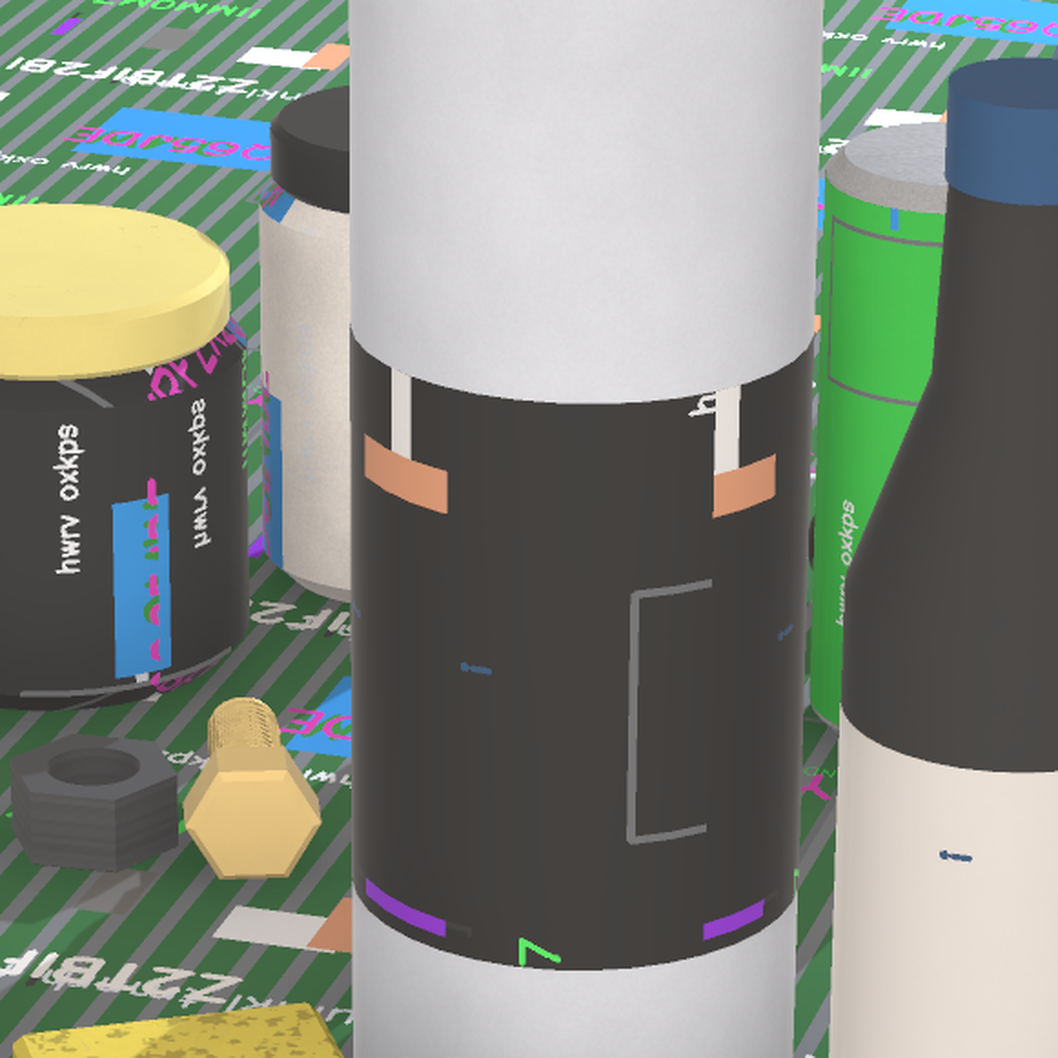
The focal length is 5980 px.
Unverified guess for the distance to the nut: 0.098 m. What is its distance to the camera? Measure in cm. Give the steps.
Physical span: about 3.5 cm
Opposite edges: (11, 803), (177, 803)
Span in the image = 177 - 11 = 166 px
Distance = focal length * physical span / span in the image = 5980 * 3.5 / 166 = 126.1 cm
